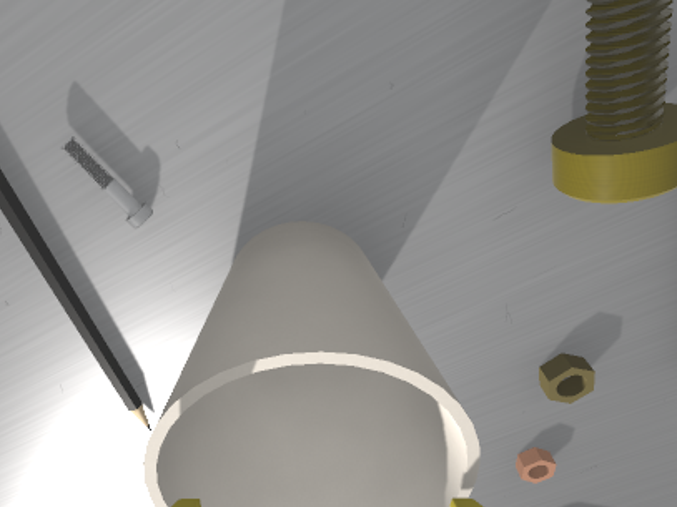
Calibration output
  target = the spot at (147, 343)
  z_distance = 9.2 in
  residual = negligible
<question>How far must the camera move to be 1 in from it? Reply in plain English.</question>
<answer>That comes to 8.2 in.</answer>
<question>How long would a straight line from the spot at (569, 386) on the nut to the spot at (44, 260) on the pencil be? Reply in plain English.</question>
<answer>In the real scene, the spot at (569, 386) on the nut and the spot at (44, 260) on the pencil are separated by 10.2 in, point to point.</answer>
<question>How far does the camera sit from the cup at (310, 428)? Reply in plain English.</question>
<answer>The camera is separated from the cup at (310, 428) by 7.8 in.</answer>
